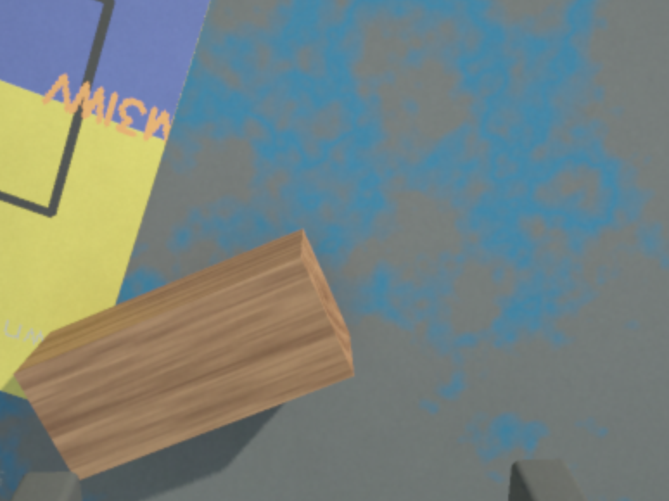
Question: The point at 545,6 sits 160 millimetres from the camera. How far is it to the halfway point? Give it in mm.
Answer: 80 millimetres.

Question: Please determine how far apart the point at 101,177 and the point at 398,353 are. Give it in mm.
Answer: 83 millimetres.

